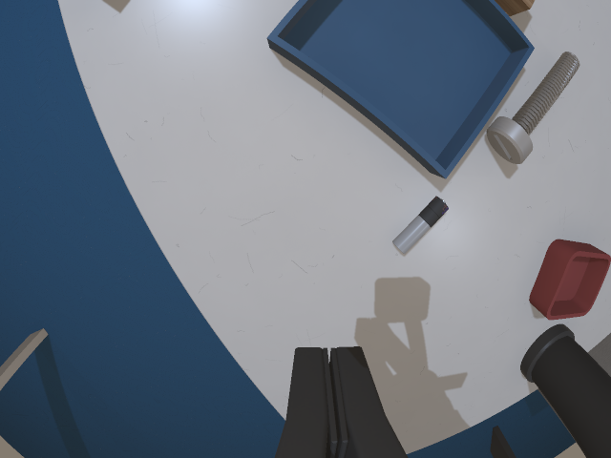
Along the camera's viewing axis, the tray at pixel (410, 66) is 0.186 m out.
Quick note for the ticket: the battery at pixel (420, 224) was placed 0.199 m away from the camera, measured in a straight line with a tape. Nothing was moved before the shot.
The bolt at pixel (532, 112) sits 0.162 m from the camera.
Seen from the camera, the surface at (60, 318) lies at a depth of 0.945 m.
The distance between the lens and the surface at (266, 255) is 0.214 m.
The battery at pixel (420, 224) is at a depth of 0.199 m.
